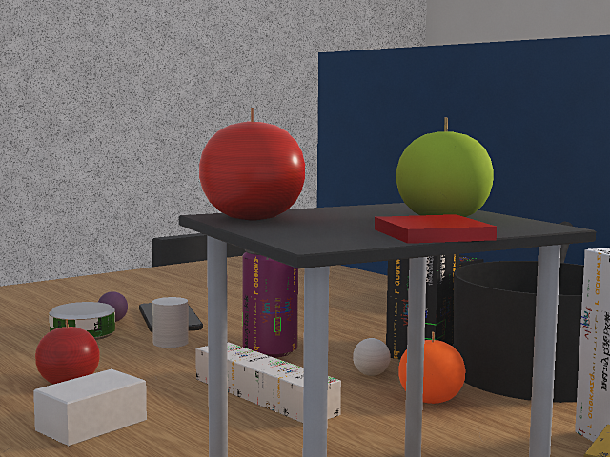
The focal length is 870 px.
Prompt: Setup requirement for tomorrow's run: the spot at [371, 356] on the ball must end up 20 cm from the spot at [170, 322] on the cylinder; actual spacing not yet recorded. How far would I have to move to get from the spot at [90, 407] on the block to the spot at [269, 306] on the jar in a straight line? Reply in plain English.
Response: Measured in 3D, the distance from the spot at [90, 407] on the block to the spot at [269, 306] on the jar is 30.2 cm.

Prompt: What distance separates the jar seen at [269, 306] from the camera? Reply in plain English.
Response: The jar seen at [269, 306] is at a depth of 104.7 cm.

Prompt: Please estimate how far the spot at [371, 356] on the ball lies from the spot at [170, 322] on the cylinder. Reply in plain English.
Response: In the real scene, the spot at [371, 356] on the ball and the spot at [170, 322] on the cylinder are separated by 27.5 cm, point to point.

